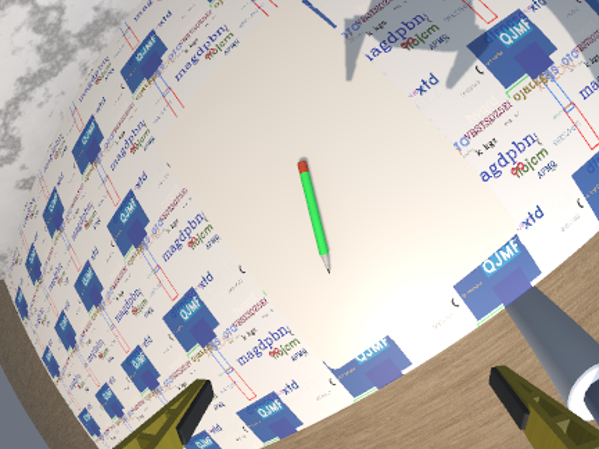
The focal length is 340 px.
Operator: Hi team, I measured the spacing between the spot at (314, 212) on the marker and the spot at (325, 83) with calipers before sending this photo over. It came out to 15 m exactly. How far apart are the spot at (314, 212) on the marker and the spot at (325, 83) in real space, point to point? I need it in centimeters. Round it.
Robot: About 15 cm, going by the photo. Is 15 m a typo?
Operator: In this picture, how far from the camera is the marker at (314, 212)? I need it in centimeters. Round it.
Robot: 37 cm.
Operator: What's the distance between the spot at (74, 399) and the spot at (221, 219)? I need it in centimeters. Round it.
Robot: 70 cm.
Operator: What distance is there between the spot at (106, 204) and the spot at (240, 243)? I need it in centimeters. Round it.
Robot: 28 cm.
